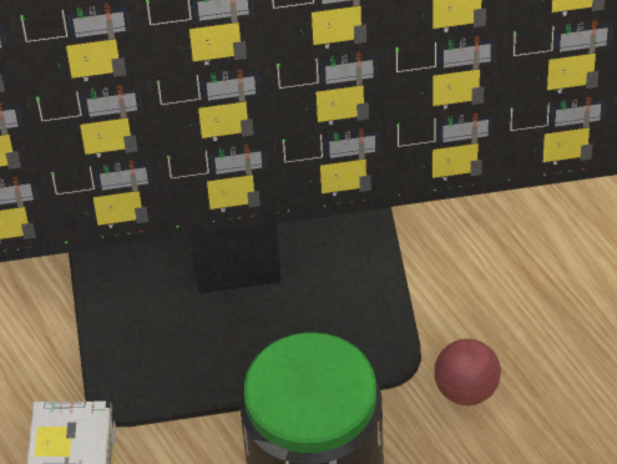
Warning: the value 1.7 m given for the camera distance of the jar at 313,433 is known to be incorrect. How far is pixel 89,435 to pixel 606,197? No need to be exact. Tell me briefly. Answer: 0.4 m or so.
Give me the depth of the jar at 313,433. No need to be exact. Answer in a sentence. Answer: That's 1.5 m.
